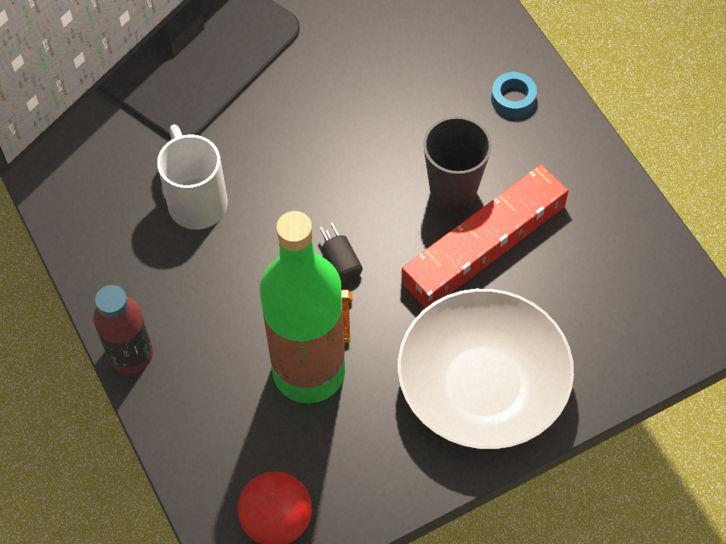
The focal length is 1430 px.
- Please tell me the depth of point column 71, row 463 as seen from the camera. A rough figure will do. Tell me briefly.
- Maybe 7 ft.
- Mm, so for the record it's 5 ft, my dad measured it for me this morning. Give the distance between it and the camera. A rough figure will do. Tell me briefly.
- Using the given value, 5 ft.
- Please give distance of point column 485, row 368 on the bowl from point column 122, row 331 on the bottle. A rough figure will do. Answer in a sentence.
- It comes to 1 ft.
